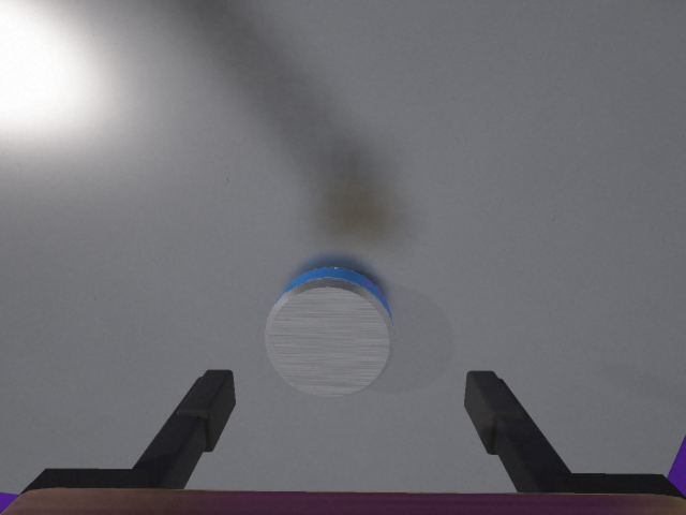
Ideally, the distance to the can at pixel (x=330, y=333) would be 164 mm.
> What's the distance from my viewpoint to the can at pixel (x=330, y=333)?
217 mm
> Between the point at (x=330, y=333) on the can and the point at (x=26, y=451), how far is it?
303 mm
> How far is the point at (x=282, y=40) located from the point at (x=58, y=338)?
275 mm
